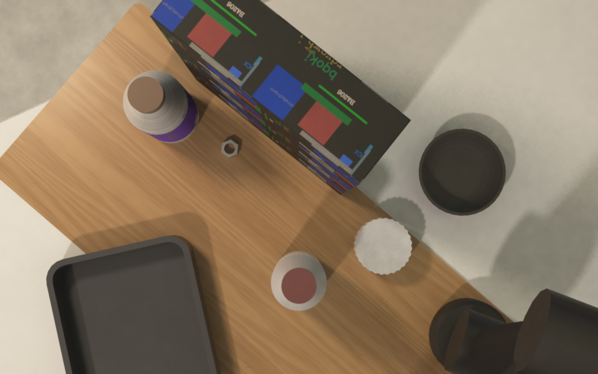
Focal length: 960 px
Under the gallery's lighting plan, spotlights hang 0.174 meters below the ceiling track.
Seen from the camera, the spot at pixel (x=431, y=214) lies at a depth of 0.963 meters.
